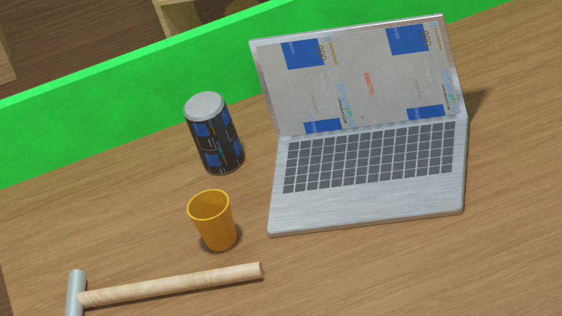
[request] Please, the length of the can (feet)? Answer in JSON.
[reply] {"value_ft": 0.4}
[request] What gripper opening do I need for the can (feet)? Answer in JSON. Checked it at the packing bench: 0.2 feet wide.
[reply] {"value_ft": 0.2}
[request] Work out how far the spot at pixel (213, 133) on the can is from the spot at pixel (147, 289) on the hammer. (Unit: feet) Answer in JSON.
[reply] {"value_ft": 0.9}
